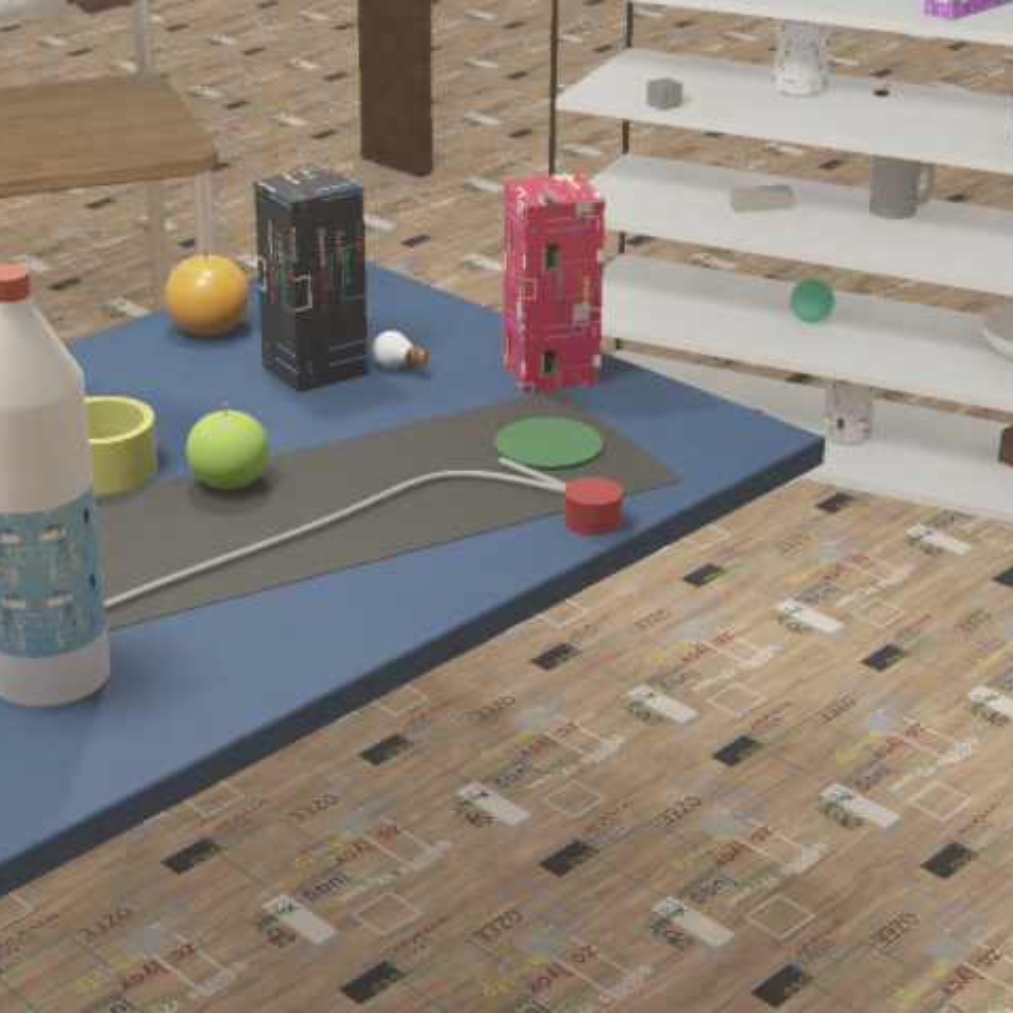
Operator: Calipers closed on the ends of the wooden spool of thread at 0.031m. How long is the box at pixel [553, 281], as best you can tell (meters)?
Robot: 0.19m
